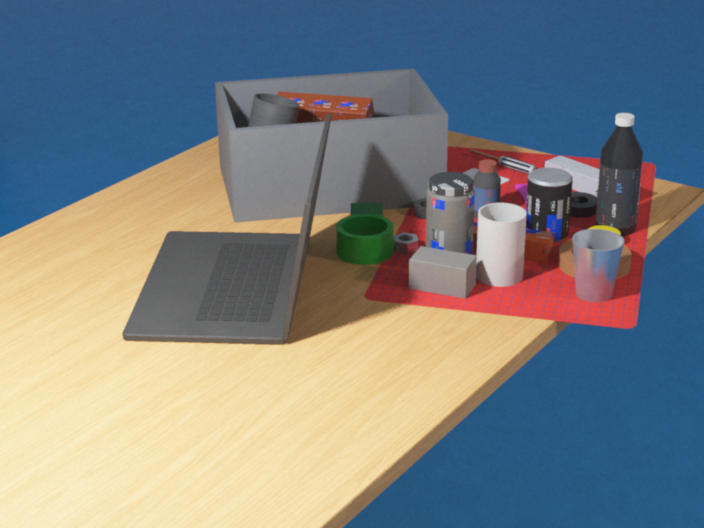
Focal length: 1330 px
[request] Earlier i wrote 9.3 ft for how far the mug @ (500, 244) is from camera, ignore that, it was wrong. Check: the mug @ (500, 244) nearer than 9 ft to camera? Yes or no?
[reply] yes
